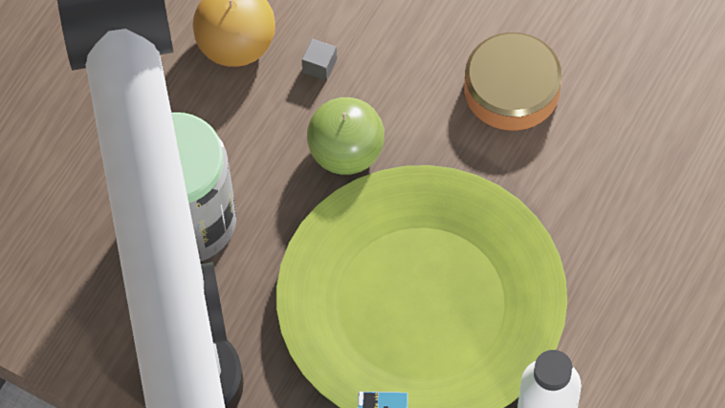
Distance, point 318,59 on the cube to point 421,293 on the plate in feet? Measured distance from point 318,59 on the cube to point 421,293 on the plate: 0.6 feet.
0.6 feet
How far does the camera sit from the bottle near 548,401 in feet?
Approximately 4.5 feet
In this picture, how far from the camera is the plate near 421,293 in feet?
Approximately 4.9 feet
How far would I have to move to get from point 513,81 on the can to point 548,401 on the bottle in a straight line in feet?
Approximately 0.8 feet
